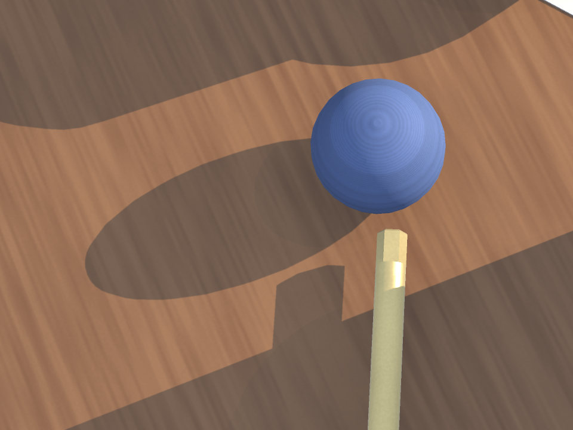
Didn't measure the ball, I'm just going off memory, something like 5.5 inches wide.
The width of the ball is 1.5 inches.
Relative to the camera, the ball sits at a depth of 16.3 inches.
